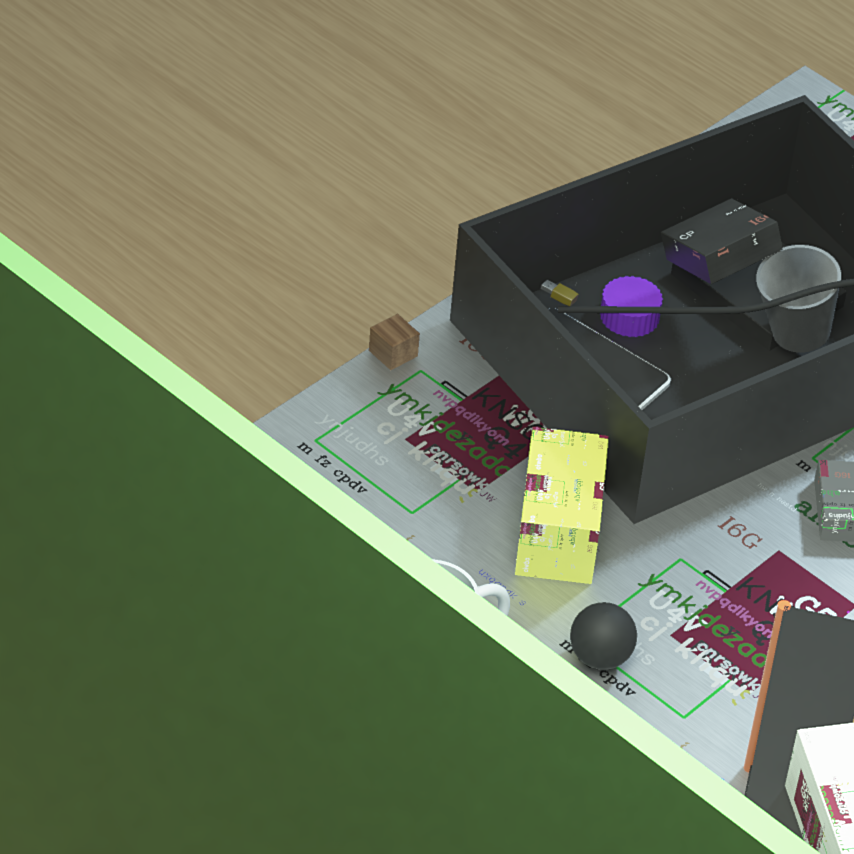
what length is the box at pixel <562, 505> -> It comes to about 0.4 feet.
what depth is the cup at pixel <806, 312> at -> The depth is 9.5 feet.
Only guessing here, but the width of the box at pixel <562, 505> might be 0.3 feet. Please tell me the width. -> 0.2 feet or so.
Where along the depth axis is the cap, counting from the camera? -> Around 9.8 feet.
